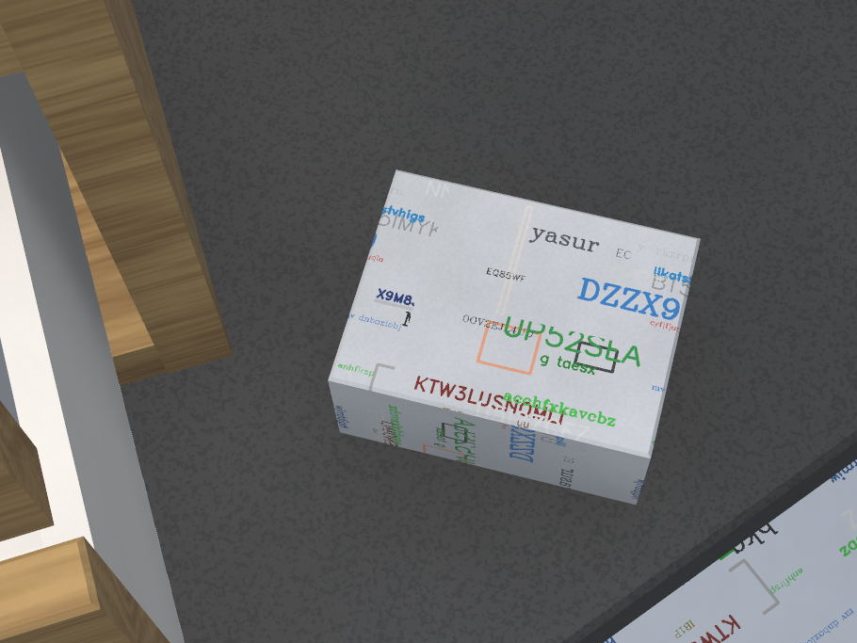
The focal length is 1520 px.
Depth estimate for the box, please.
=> 0.353 metres
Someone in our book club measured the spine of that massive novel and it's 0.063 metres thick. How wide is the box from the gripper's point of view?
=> 0.075 metres
